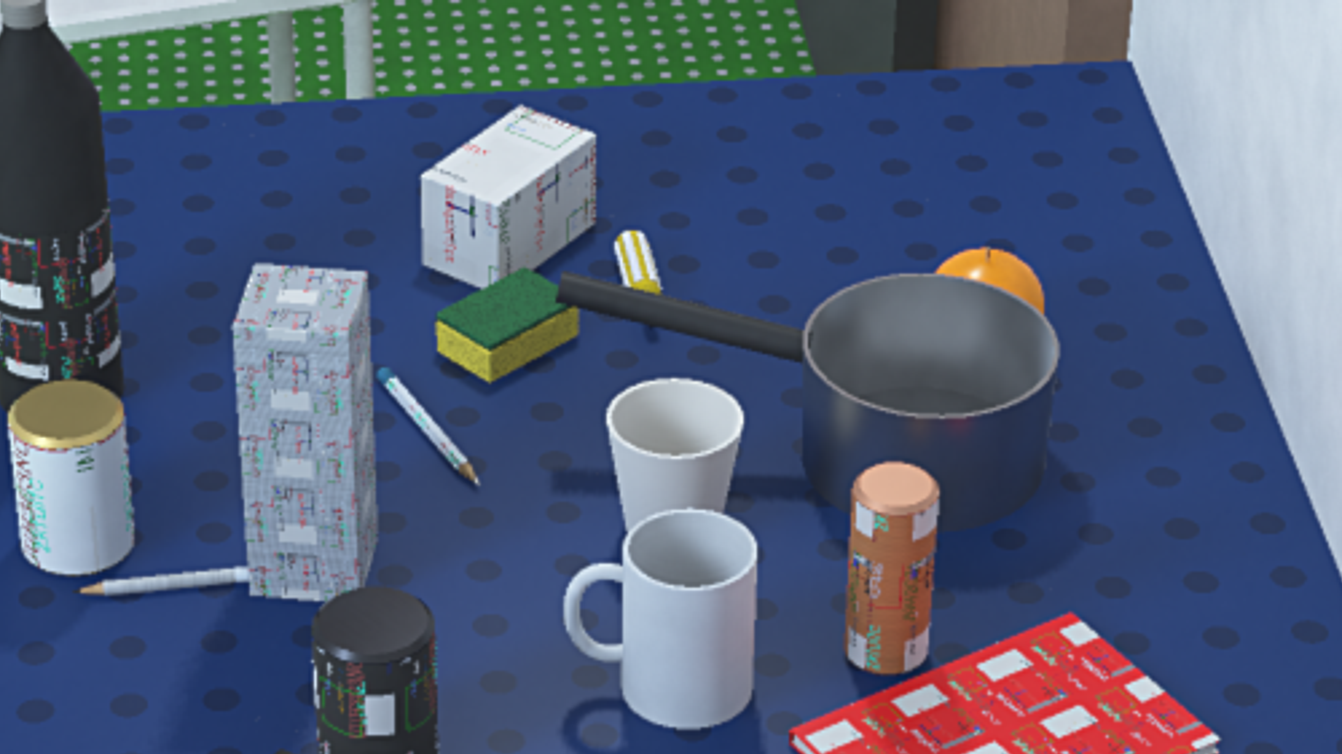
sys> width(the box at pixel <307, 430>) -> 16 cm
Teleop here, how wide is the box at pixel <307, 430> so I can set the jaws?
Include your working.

Actual span ≈ 16.0 cm (from the question)
Answer: 16.0 cm
